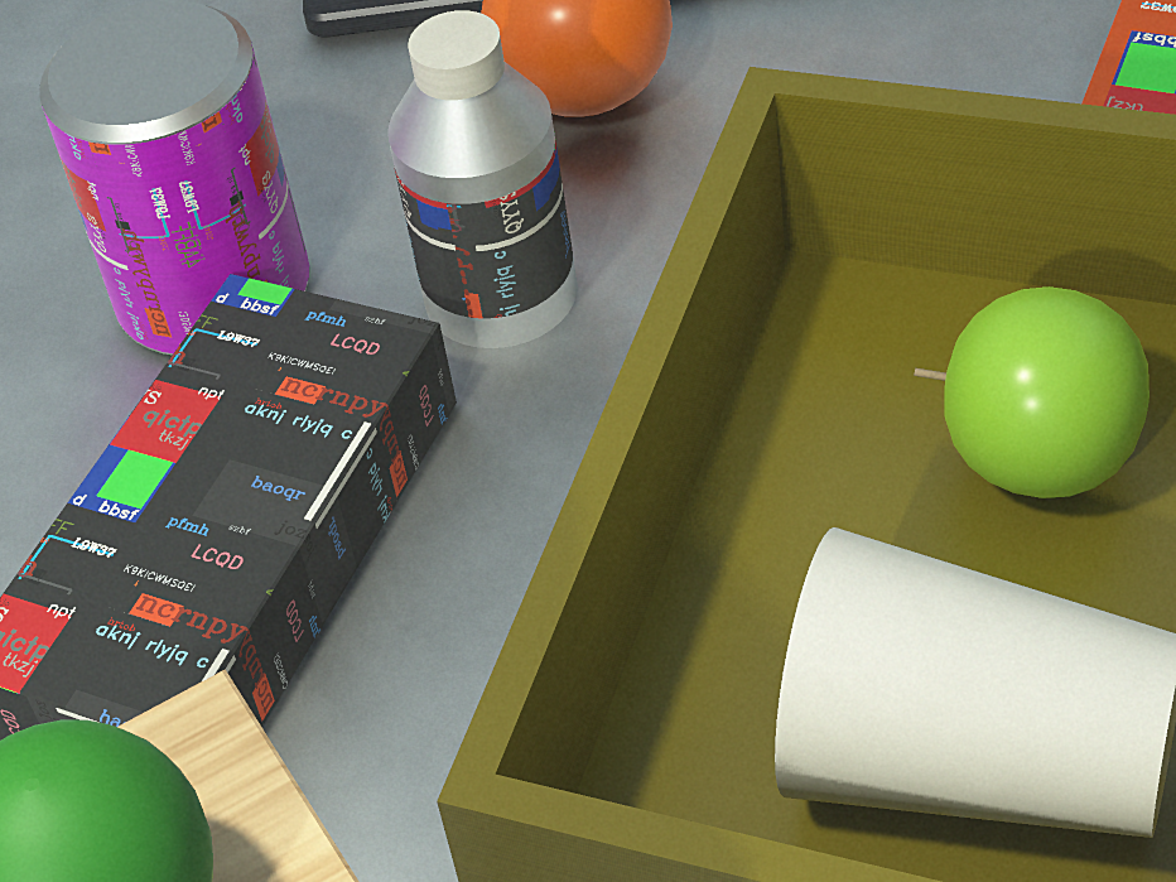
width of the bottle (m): 0.054
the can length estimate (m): 0.101
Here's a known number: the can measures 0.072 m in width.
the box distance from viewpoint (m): 0.727
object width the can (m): 0.072
